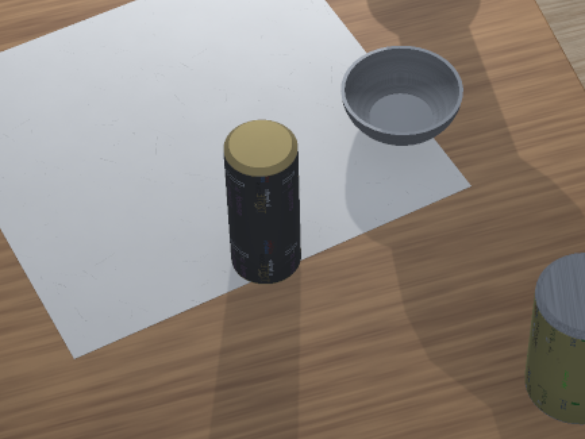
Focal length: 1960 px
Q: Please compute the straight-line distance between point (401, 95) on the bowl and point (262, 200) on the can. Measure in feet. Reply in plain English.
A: Around 0.8 feet.
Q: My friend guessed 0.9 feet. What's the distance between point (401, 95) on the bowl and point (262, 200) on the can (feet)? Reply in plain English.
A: I'd say 0.8 feet.
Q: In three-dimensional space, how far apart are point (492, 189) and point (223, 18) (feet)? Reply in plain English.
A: roughly 0.9 feet
